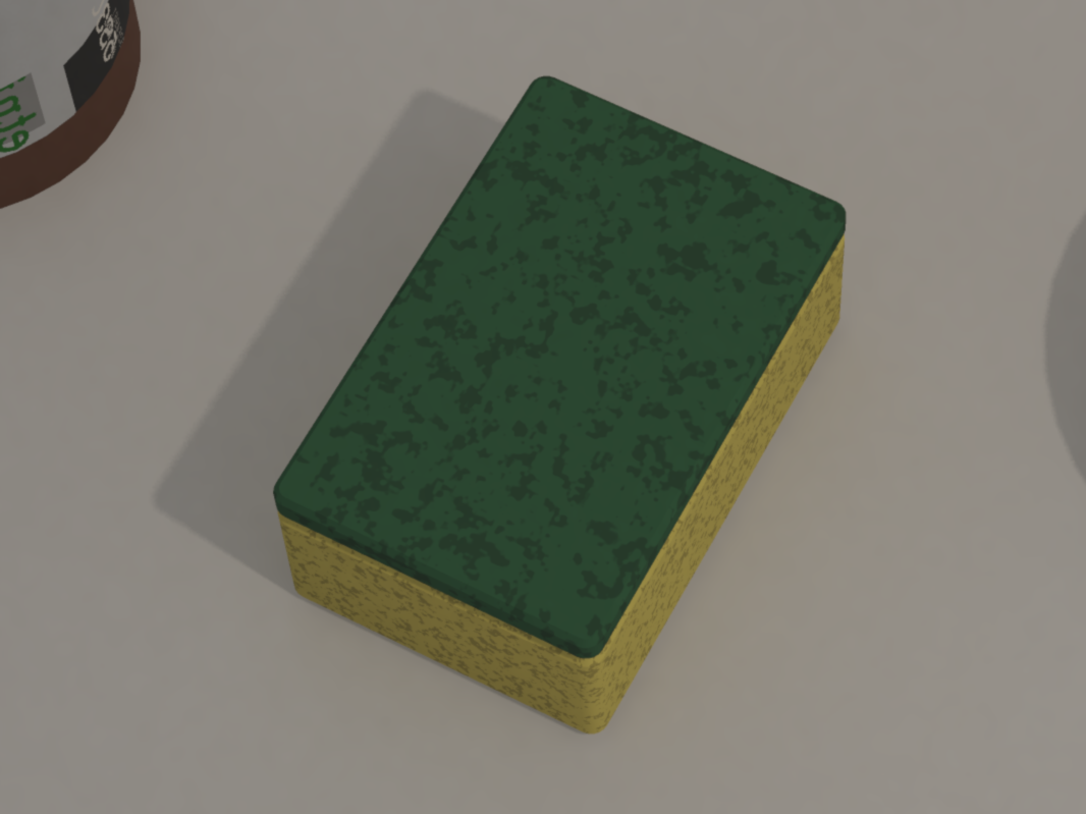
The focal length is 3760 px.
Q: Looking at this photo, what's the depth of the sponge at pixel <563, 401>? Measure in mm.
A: 581
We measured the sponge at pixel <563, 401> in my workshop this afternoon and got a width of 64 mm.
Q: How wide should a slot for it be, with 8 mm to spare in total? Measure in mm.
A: 72
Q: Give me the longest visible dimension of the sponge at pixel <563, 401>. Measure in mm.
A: 93
